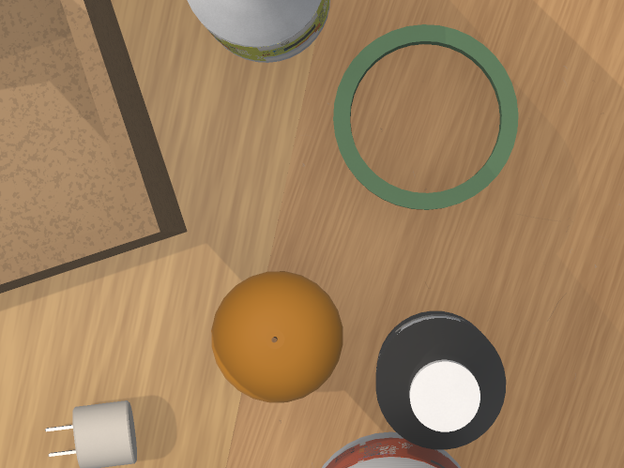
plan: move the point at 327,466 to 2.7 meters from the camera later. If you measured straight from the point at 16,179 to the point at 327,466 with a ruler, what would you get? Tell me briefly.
Taking depth into account, the point at 16,179 and the point at 327,466 are 0.2 meters apart.
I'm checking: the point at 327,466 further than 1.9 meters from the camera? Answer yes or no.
no
